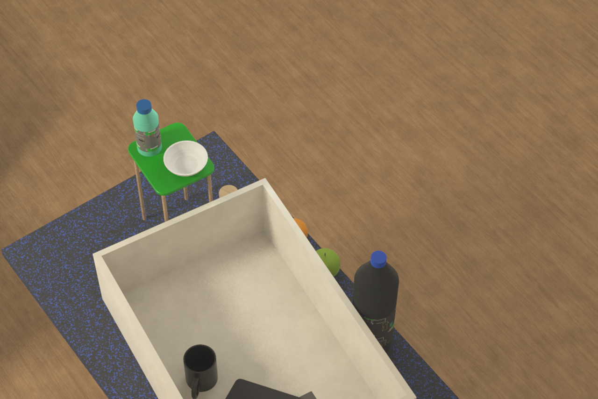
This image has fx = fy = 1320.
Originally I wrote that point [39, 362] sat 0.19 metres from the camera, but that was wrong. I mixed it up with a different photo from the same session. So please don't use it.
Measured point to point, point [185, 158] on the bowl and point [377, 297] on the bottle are 0.5 metres apart.
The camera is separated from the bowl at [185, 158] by 2.73 metres.
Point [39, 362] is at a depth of 3.51 metres.
